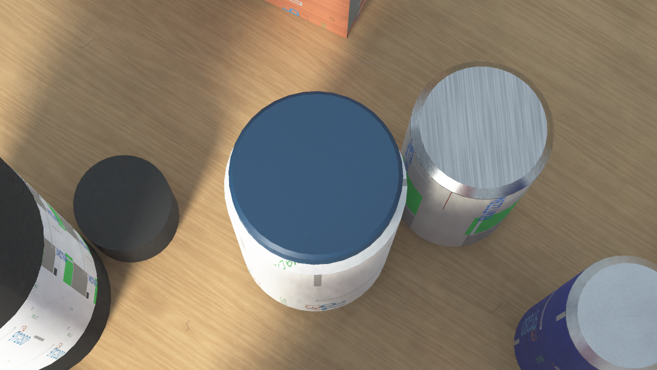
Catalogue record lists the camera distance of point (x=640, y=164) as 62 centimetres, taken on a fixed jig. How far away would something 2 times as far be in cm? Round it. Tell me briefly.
Going by the figure you gave, it's 124 centimetres.
